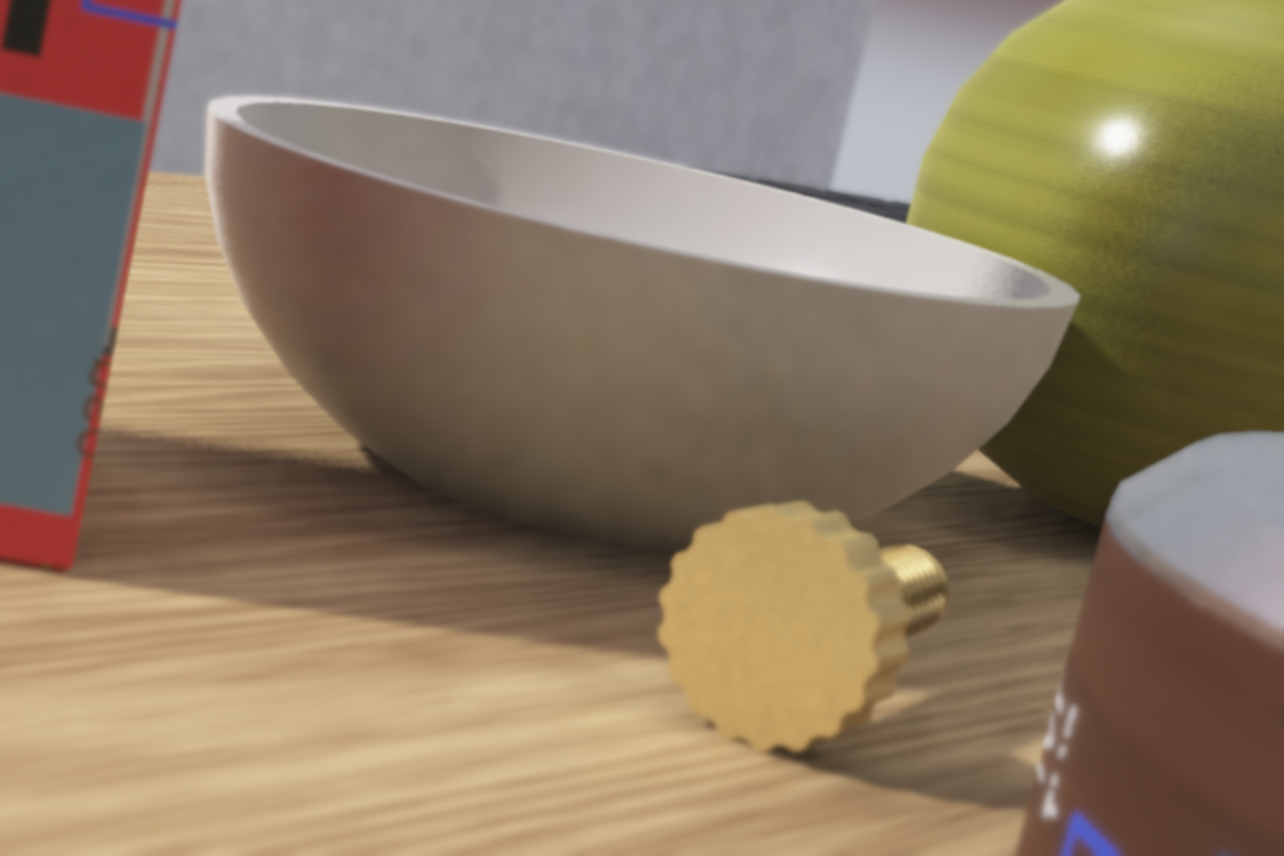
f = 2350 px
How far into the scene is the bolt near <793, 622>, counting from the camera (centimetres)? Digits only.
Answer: 18.4
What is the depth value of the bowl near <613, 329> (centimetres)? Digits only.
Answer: 21.2
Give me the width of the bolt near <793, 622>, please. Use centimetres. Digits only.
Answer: 1.9
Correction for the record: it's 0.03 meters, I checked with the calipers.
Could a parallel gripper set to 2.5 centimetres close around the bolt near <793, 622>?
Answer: nope
